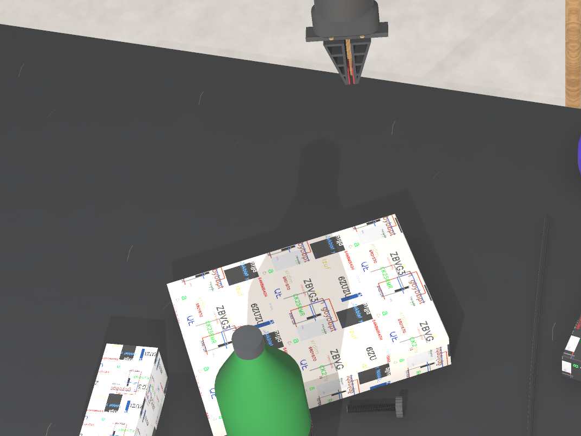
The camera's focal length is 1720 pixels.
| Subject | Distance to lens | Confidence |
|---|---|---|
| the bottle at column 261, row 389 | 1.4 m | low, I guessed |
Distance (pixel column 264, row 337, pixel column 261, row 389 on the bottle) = 0.3 m.
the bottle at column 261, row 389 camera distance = 1.7 m.
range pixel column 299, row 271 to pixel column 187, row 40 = 1.4 m.
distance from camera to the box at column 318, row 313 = 2 m.
